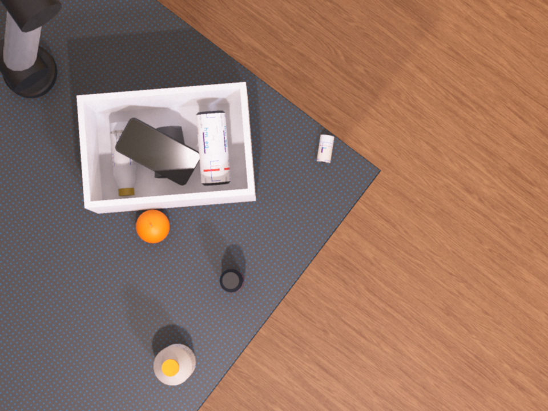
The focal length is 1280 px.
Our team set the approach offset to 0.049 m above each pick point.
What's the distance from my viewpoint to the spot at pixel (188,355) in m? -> 2.28
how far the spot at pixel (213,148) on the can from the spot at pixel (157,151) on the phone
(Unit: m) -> 0.11
